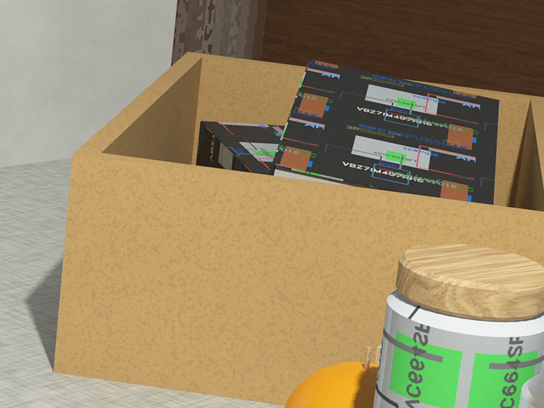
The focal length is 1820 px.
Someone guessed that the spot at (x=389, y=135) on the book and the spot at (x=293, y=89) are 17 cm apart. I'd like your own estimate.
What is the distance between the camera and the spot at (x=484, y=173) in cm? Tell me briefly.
Roughly 106.9 cm from the viewpoint.
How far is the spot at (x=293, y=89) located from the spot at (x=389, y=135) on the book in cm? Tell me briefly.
It's about 21.2 cm.
